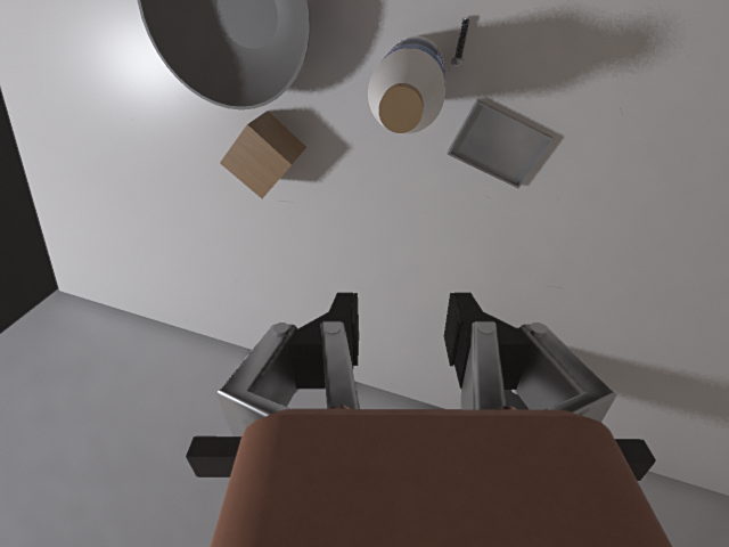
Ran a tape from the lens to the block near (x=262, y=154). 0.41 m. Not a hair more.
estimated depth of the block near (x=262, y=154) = 0.41 m
